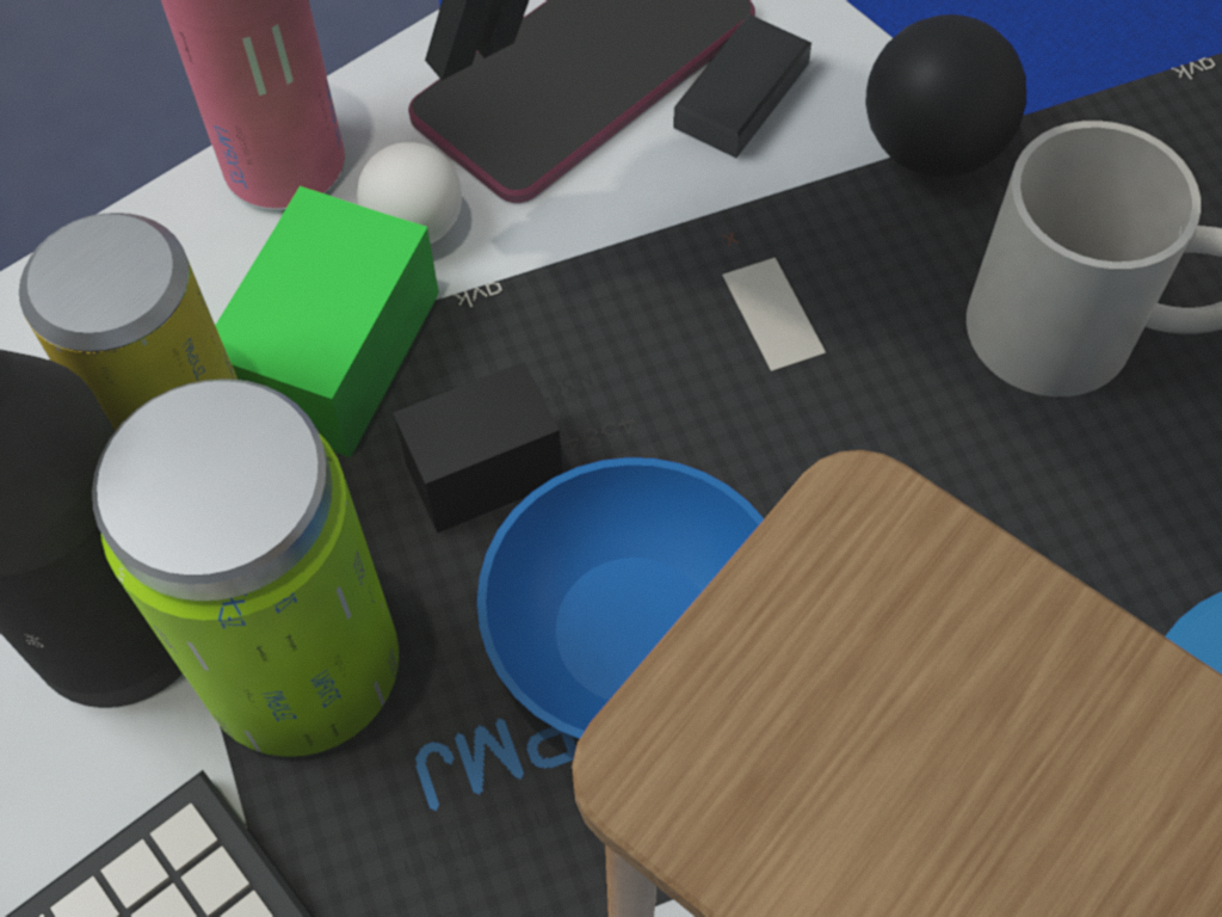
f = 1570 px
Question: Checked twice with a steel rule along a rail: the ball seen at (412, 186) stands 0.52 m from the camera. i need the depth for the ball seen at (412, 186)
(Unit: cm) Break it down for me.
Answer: Distance = 52.0 cm (as stated)
So the depth is 52.0 cm.
